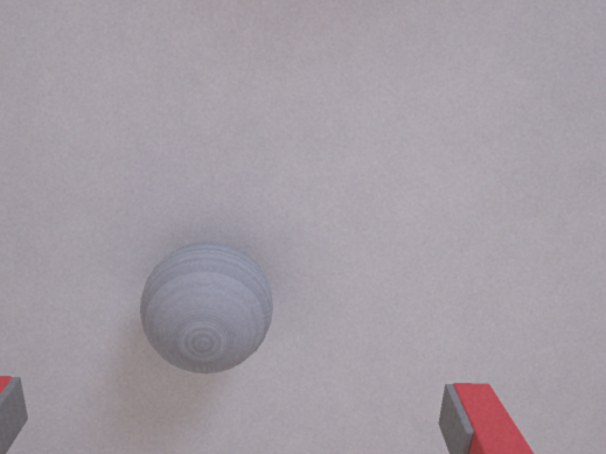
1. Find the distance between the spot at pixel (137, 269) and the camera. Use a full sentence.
The distance from the camera to the spot at pixel (137, 269) is 19.4 centimetres.
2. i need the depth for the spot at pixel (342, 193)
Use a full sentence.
The depth of the spot at pixel (342, 193) is 19 centimetres.
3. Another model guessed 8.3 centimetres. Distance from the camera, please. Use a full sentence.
The camera sees the spot at pixel (342, 193) at a depth of 19 centimetres.
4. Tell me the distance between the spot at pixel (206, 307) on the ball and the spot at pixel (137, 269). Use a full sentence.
The spot at pixel (206, 307) on the ball and the spot at pixel (137, 269) are 4.9 centimetres apart.
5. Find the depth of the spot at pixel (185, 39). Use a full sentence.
The distance from the camera to the spot at pixel (185, 39) is 16.7 centimetres.
